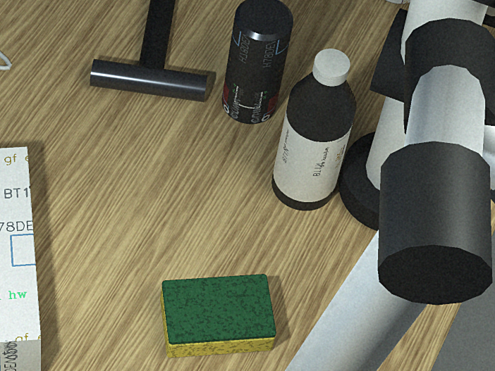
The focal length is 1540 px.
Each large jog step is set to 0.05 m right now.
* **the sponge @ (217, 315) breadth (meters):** 0.07
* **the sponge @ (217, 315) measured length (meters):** 0.09
